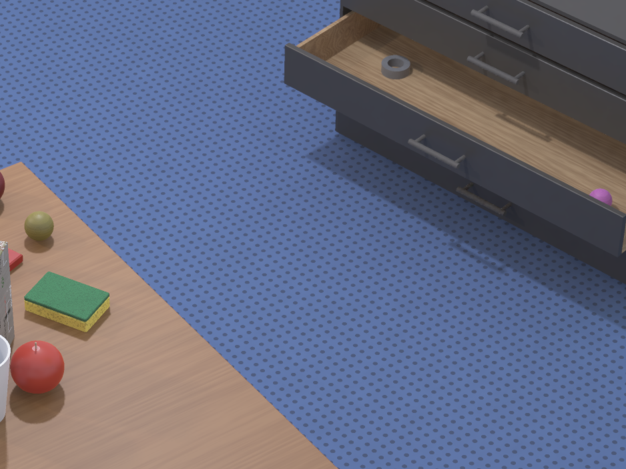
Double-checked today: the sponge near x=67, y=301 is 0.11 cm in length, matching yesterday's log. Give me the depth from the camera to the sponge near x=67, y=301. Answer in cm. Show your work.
0.11 cm can't be right, so I'll go by the picture.
Actual size ~ 10.7 cm
Edge pixels: (32, 289), (102, 314)
Size in the image = sqrt((102 - 32)**2 + (314 - 289)**2) = 74 px
Focal length ~ 2330 px
Depth = focal length * actual size / size in the image = 2330 * 10.7 / 74 = 336.9 cm
